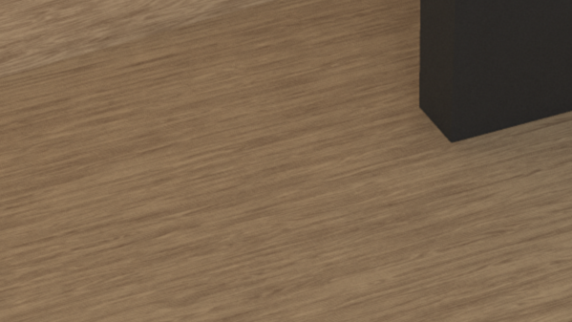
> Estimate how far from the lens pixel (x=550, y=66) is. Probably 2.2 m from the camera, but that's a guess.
2.56 m
